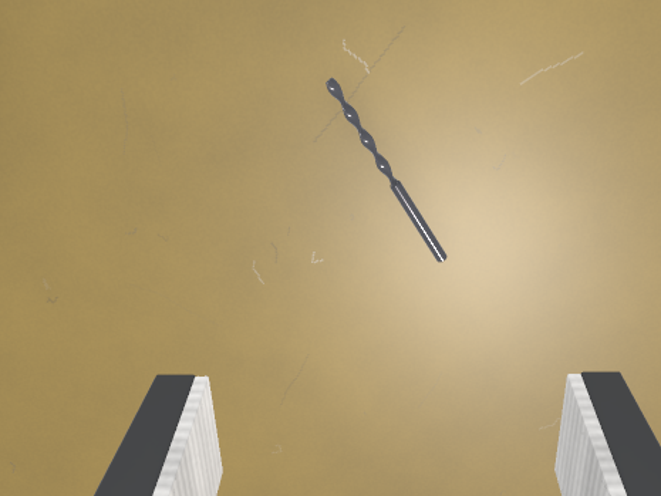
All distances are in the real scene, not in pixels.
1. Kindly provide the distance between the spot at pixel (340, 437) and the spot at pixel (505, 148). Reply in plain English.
Measured point to point, the spot at pixel (340, 437) and the spot at pixel (505, 148) are 9.8 centimetres apart.
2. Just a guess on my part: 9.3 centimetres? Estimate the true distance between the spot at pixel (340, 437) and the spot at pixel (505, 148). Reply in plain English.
The 3D distance between the spot at pixel (340, 437) and the spot at pixel (505, 148) comes to 9.8 centimetres.
